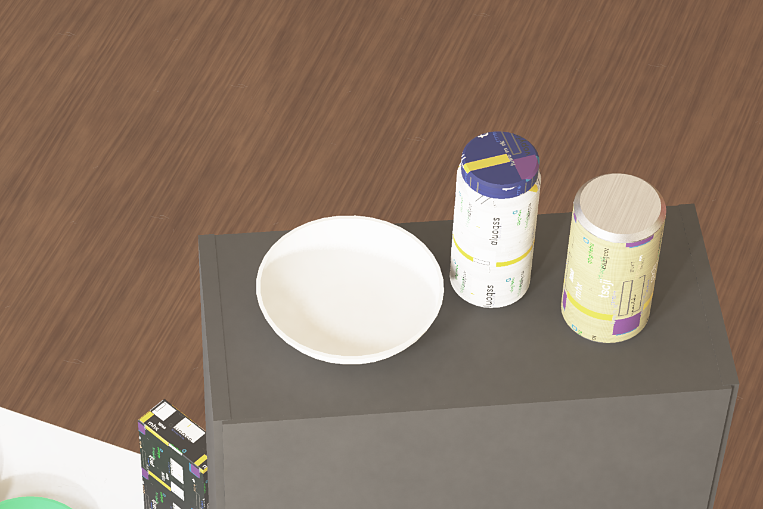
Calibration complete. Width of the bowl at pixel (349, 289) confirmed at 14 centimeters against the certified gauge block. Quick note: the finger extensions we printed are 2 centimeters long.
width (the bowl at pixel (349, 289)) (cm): 14
